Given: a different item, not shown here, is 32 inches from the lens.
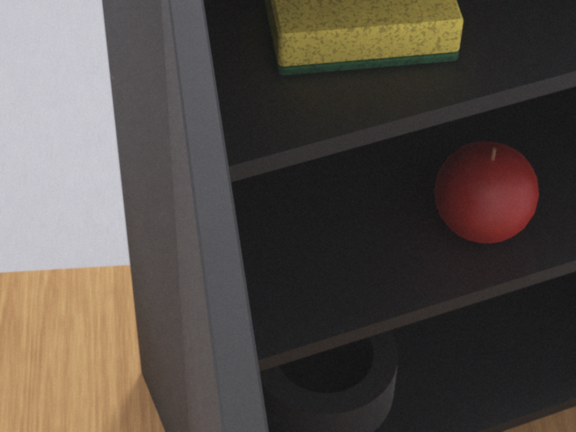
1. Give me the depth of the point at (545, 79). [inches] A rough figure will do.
Approximately 32 inches.
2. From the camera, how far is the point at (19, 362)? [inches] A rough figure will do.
Approximately 45 inches.
